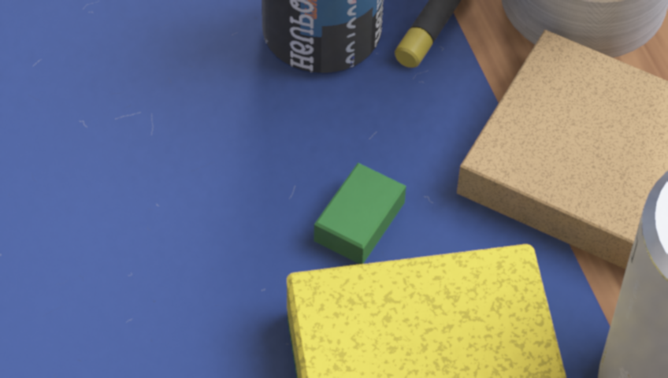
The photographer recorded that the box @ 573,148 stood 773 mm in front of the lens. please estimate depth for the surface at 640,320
658 mm from the camera.
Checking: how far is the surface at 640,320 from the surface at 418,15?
Straight line: 222 mm.
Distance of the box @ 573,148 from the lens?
773 mm from the camera.
